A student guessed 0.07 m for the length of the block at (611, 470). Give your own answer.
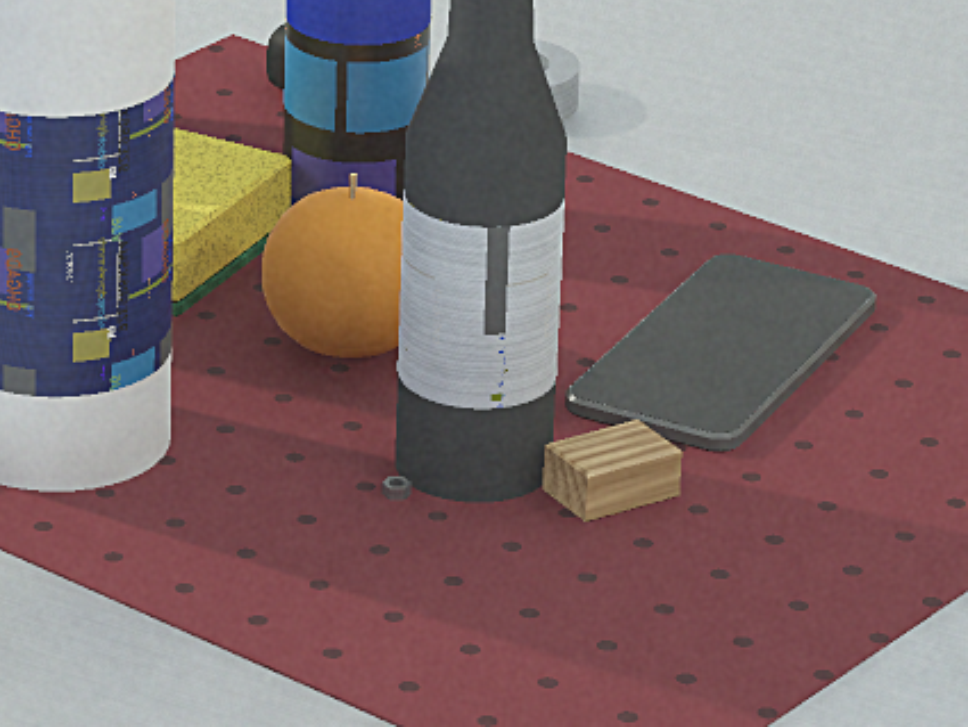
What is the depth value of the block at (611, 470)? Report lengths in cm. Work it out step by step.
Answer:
Actual size ≈ 5.3 cm
Edges: (543, 489), (679, 452)
Size in pixels = sqrt((679 - 543)^2 + (489 - 452)^2) = 141 px
Focal length ≈ 4980 px
Depth = focal length * actual size / size in pixels = 4980 * 5.3 / 141 = 187.2 cm
